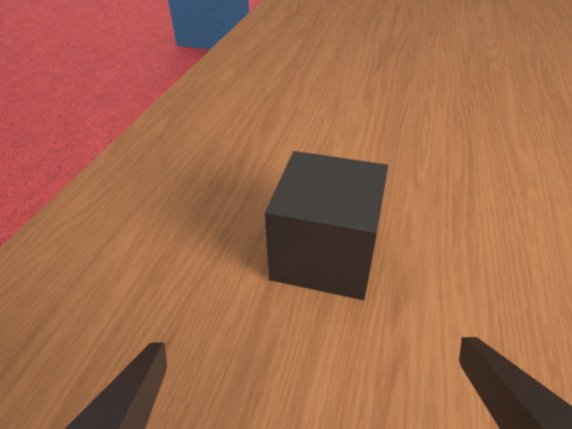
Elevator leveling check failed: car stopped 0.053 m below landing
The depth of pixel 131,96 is 1.743 m.
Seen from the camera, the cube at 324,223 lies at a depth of 0.171 m.
